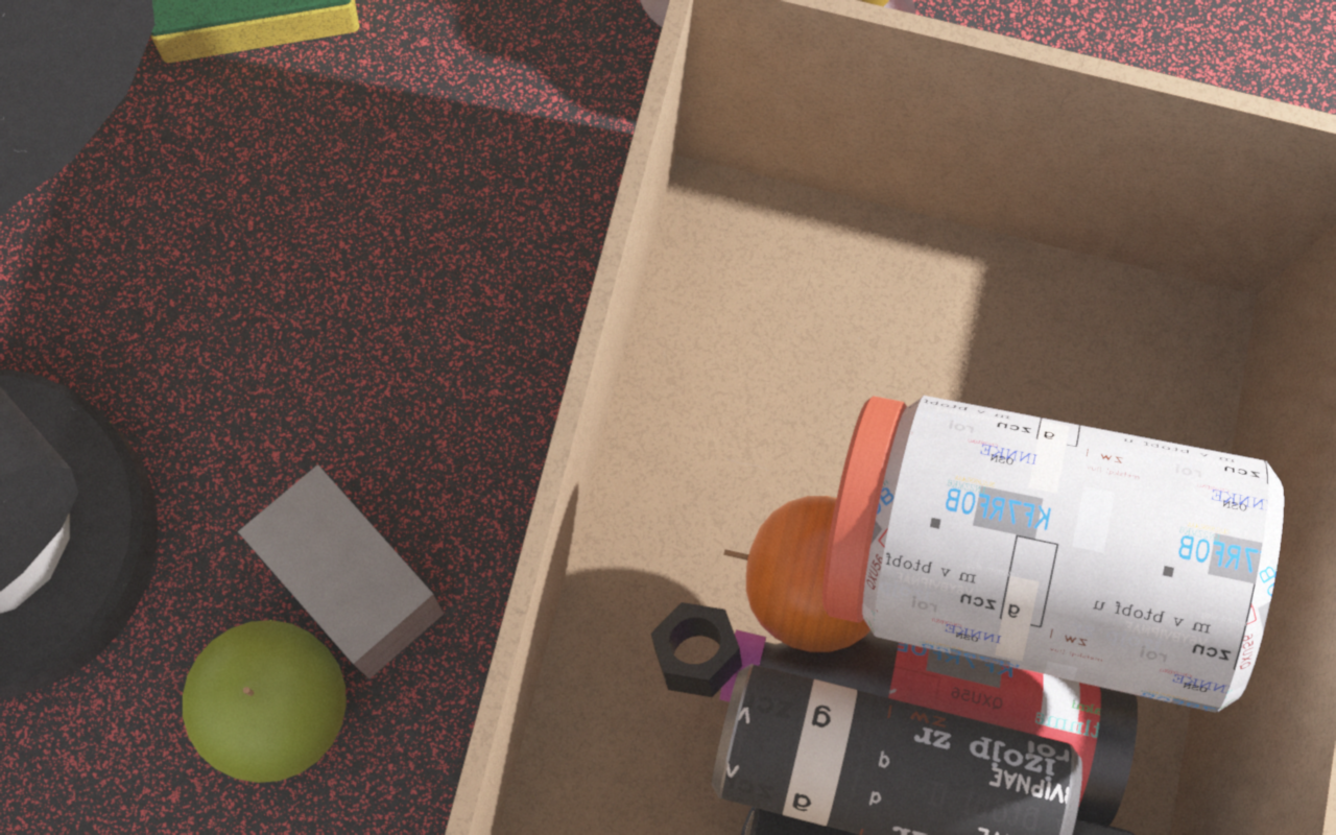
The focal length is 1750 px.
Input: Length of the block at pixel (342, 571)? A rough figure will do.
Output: About 0.09 metres
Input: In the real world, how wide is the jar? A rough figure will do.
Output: About 0.09 metres
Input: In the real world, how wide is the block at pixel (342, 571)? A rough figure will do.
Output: About 0.04 metres
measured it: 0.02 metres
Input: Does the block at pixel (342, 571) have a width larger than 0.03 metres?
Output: Nope
